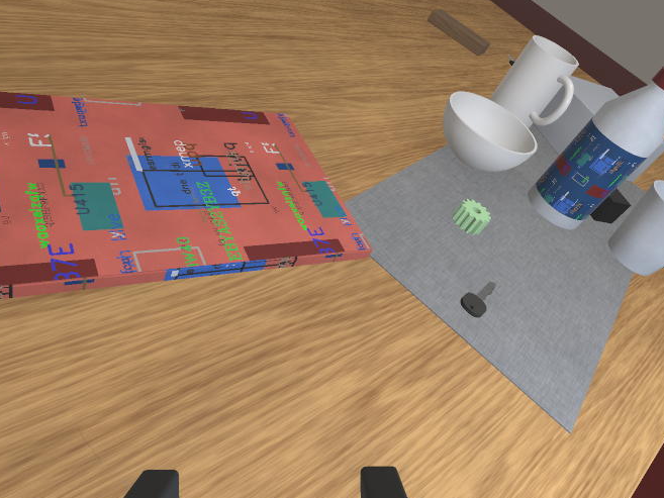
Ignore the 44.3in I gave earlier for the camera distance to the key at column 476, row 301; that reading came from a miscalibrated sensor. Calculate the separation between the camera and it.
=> I'd say 16.8in.
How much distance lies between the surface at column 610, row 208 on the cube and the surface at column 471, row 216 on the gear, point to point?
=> Roughly 9.2in.
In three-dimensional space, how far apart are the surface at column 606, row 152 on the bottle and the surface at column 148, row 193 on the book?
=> Estimated: 16.9in.
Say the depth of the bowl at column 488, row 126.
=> 24.8in from the camera.
